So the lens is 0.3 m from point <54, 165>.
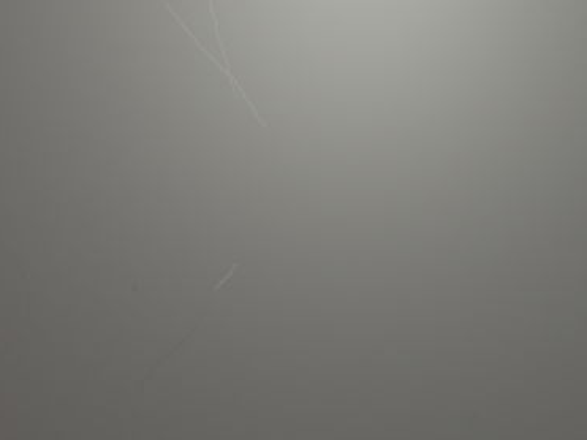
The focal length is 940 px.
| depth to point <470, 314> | 0.287 m |
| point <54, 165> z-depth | 0.3 m |
